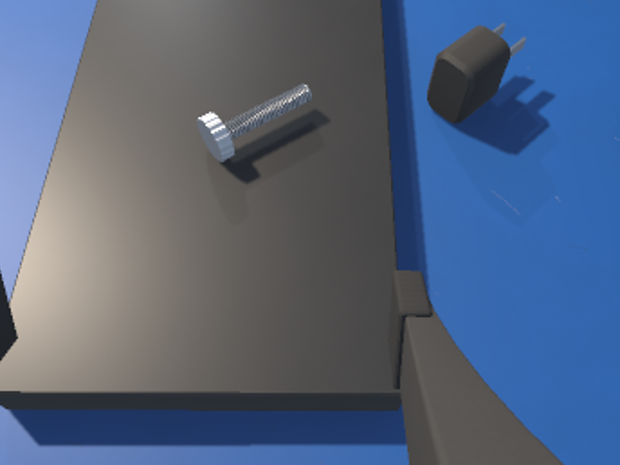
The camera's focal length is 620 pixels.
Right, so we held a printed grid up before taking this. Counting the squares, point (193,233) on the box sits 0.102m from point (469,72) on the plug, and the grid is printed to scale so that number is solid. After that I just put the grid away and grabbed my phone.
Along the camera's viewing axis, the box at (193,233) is 0.179m out.
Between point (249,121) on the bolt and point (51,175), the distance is 0.061m.
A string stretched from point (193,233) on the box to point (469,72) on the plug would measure 0.102m.
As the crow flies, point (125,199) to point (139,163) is 0.013m.
